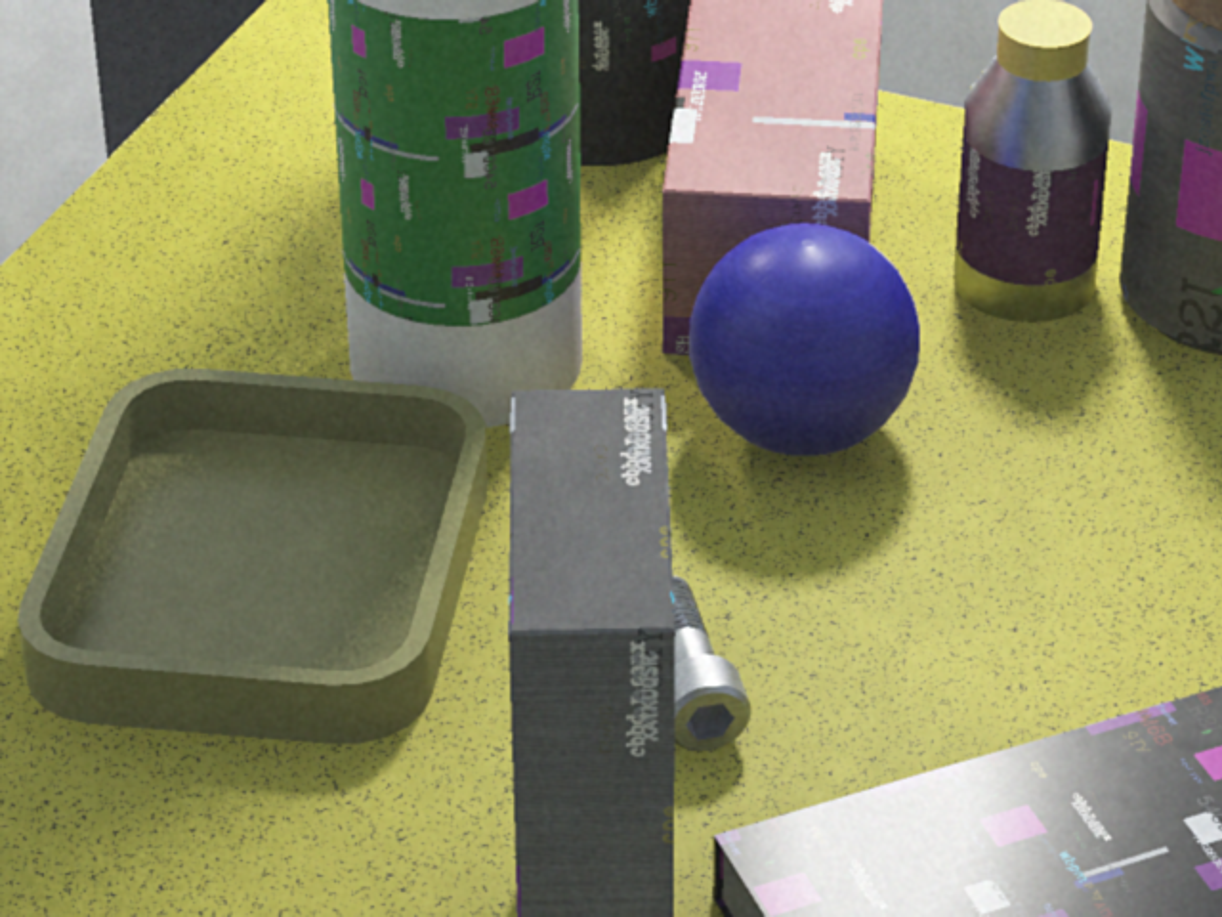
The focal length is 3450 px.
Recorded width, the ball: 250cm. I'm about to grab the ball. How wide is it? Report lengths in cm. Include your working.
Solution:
250cm can't be right, so I'll go by the picture.
Distance from the camera ≈ 107.0 cm
Edge pixels: (690, 340), (919, 340)
Span in the image = 919 − 690 = 229 px
True span = distance from the camera × span in the image / focal length = 107.0 × 229 / 3450 = 7.1 cm
